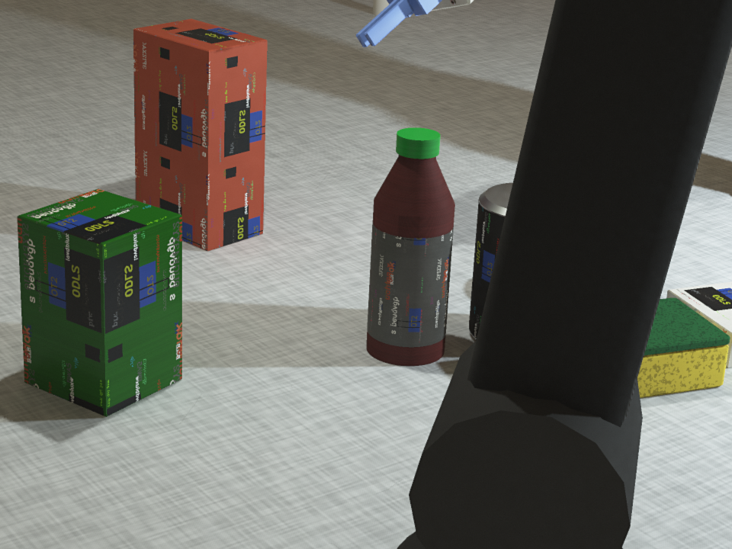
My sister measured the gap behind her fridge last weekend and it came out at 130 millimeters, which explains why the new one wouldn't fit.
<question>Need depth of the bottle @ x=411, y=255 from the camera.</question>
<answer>1030 millimeters</answer>
